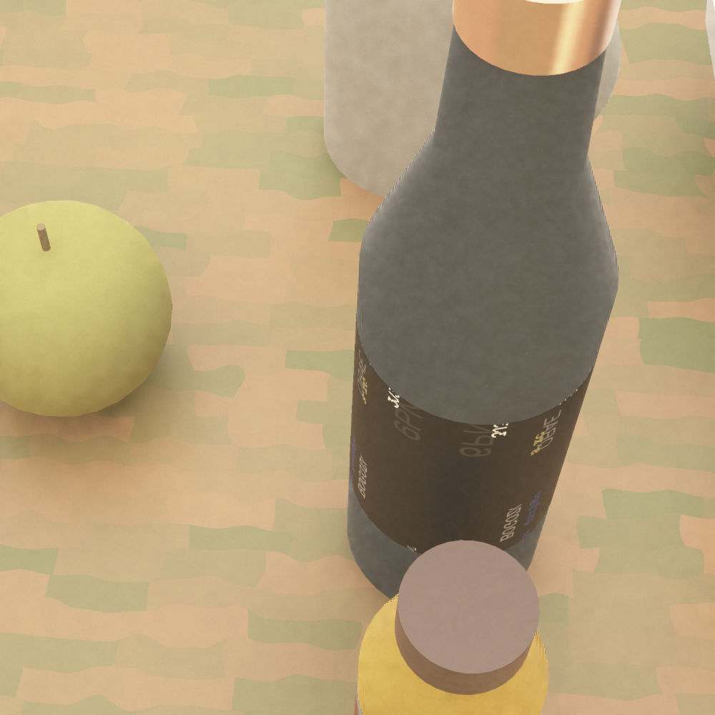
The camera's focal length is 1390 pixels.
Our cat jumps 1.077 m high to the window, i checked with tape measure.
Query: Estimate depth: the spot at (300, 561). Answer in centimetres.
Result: 42.8 centimeters
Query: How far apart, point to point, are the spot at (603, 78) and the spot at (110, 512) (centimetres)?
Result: 21.2 centimeters
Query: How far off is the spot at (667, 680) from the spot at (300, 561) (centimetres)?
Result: 11.5 centimeters
